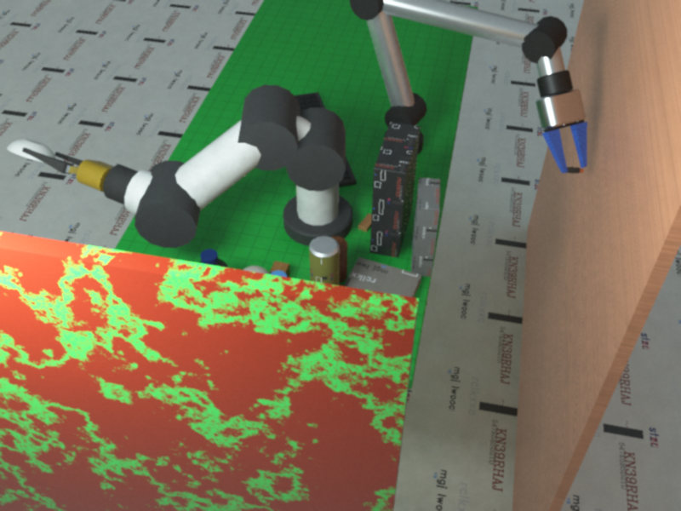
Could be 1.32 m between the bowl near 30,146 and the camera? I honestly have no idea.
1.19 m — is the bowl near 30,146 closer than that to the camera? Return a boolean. False
